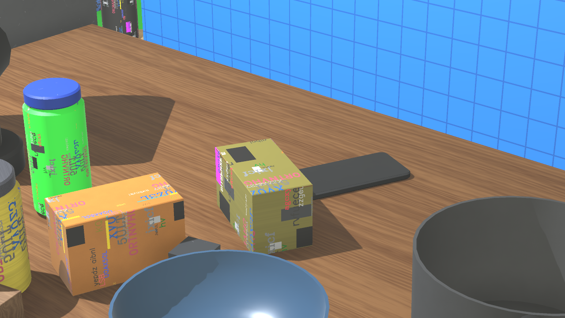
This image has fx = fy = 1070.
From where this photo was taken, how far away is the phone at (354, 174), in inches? 50.5 inches
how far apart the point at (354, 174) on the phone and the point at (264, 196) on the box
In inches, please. 8.4 inches
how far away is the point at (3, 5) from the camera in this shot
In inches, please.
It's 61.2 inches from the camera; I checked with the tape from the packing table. 61.2 inches
